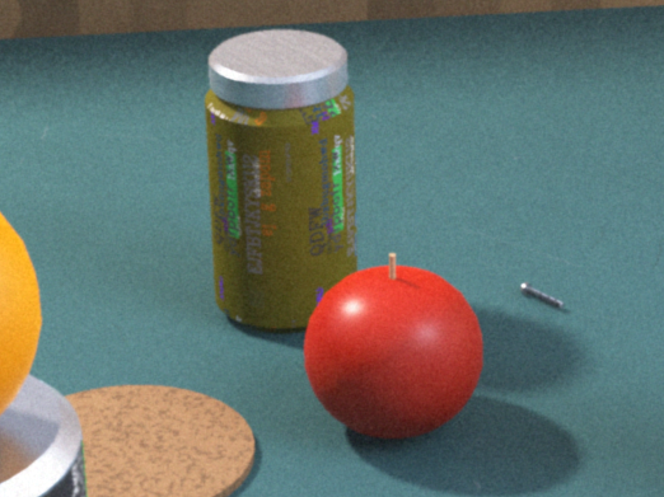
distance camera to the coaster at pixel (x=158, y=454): 89.6 cm.
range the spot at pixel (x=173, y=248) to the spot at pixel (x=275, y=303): 10.6 cm.
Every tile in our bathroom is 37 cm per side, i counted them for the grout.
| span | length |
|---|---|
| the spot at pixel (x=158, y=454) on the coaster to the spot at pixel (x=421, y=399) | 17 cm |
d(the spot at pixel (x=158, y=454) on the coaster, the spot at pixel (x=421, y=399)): 17 cm.
